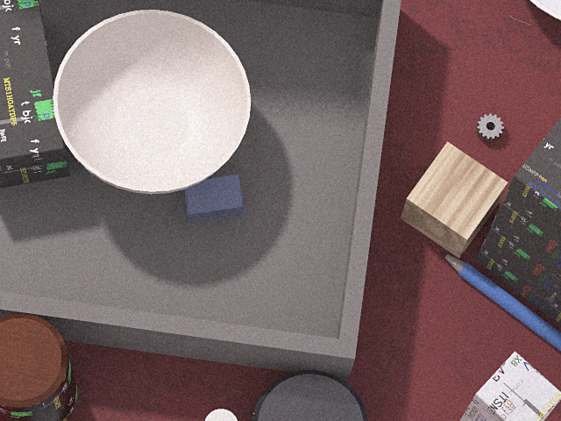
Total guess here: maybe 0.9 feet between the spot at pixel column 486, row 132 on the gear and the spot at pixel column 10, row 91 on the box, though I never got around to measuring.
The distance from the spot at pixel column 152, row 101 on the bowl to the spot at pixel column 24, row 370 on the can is 0.8 feet.
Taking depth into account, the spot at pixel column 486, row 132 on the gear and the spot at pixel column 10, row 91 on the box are 1.2 feet apart.
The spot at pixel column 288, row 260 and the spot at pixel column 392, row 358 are 0.4 feet apart.
